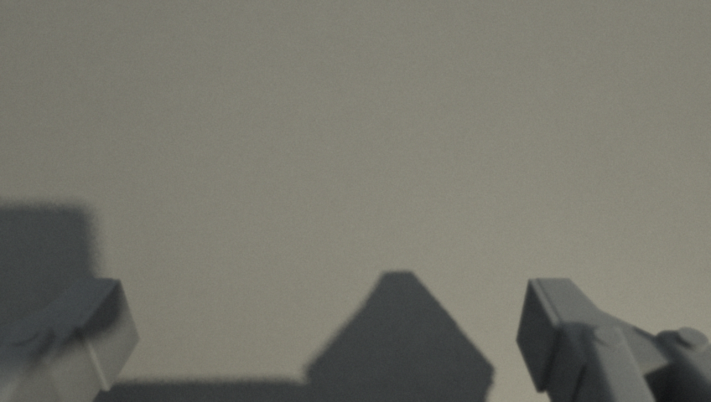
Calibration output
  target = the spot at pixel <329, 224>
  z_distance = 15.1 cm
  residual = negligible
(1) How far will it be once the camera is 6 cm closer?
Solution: That comes to 9.1 cm.
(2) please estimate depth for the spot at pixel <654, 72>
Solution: 20.1 cm.
